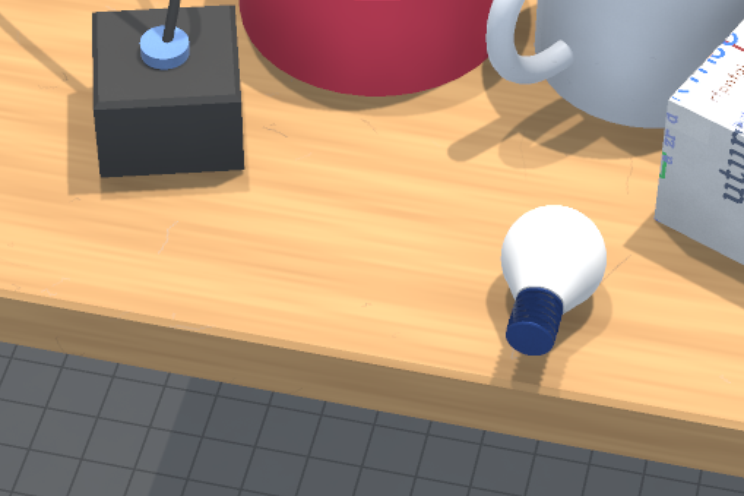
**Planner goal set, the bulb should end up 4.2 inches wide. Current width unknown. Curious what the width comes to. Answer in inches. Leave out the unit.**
1.3

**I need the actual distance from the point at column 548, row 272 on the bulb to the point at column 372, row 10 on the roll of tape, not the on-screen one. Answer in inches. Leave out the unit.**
5.1

